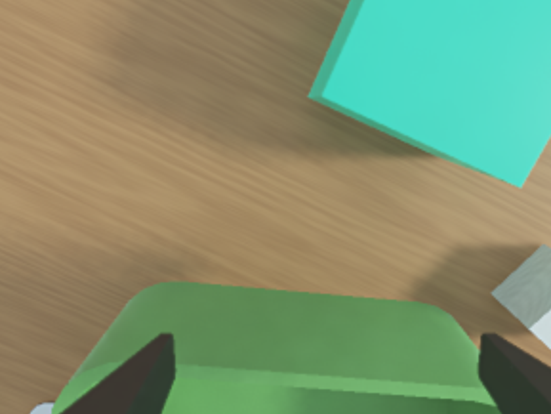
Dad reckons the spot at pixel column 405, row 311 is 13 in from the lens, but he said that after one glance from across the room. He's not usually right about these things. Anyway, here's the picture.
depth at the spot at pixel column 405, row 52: 4.2 in
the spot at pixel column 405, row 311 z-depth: 6.9 in
